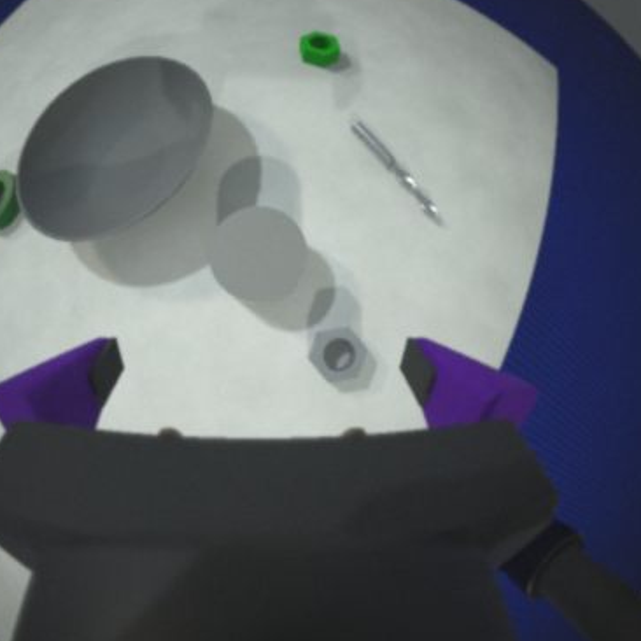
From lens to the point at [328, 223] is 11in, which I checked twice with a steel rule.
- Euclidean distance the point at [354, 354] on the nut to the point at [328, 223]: 4in.
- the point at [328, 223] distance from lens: 11in.
